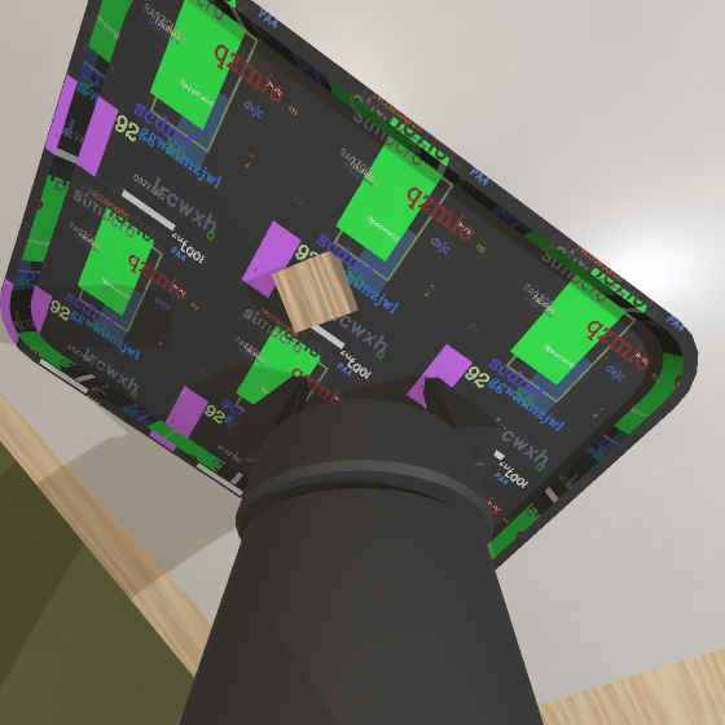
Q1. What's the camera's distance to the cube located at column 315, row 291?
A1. The camera is 4.8 in from the cube located at column 315, row 291.

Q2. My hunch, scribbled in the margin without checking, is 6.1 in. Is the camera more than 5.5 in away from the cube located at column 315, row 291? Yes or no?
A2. no

